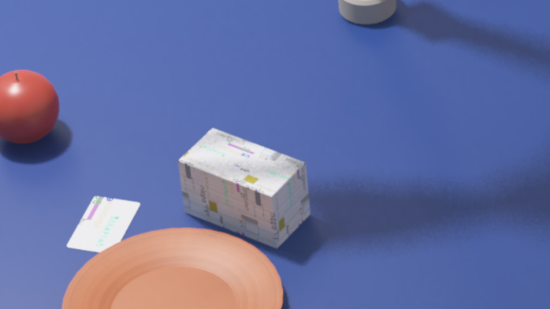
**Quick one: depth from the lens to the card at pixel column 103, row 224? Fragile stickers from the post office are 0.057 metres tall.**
~2.62 metres

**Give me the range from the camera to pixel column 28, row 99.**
~2.69 metres

